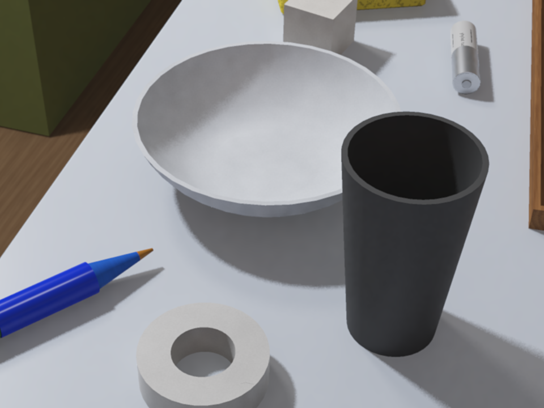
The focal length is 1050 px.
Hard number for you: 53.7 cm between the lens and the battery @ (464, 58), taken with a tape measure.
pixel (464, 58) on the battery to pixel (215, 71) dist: 12.9 cm
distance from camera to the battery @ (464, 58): 53.7 cm
